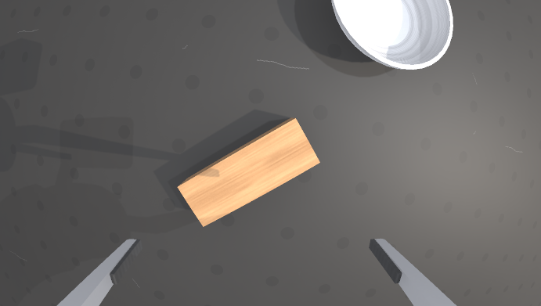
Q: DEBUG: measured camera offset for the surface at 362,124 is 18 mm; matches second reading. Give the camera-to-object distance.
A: That 18 mm doesn't fit this picture. I'd estimate 18.4 centimetres.
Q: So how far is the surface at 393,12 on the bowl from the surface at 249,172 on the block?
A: About 16 centimetres apart.
